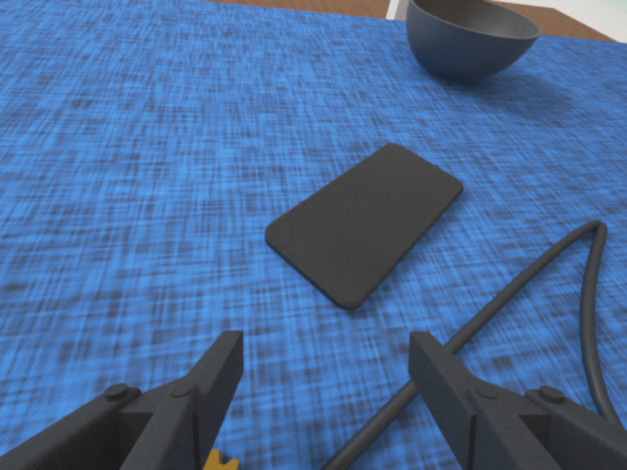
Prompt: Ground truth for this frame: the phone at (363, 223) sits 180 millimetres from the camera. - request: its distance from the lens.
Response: 180 millimetres

